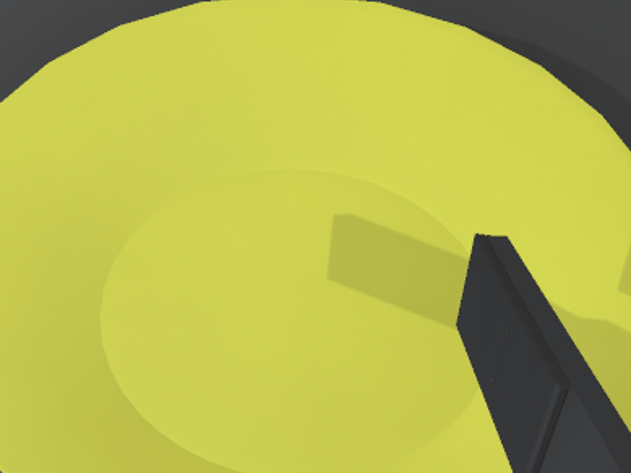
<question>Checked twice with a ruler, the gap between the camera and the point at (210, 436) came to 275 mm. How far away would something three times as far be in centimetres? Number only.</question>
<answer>82.5</answer>
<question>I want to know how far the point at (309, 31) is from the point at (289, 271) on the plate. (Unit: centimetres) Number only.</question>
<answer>9.6</answer>
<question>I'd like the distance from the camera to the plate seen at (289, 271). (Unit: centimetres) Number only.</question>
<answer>22.9</answer>
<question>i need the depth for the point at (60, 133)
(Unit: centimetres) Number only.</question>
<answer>18.6</answer>
